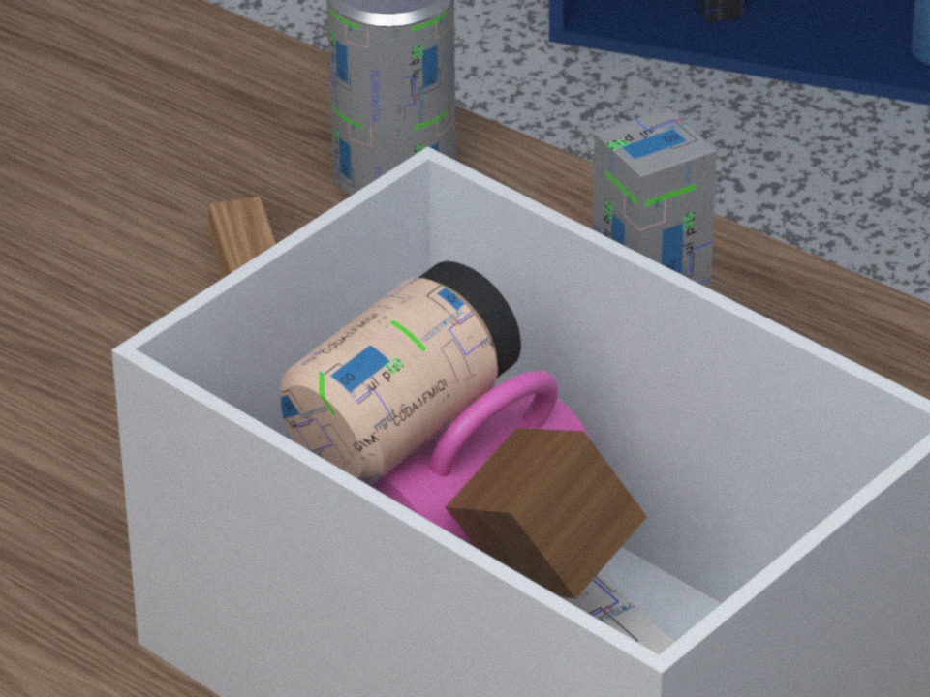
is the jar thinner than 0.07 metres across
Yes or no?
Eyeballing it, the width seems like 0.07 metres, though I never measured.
Yes.
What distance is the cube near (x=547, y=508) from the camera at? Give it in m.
Approx. 1.43 metres.
